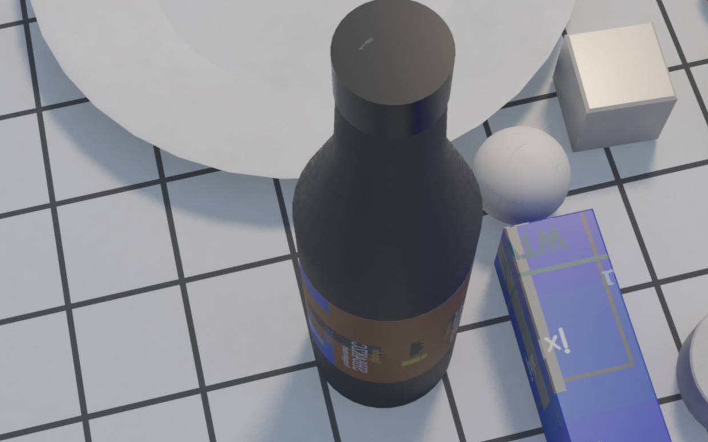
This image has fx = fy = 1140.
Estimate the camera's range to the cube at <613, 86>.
approx. 48.7 cm

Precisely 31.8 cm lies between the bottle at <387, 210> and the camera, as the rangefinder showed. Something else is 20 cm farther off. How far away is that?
51.8 cm

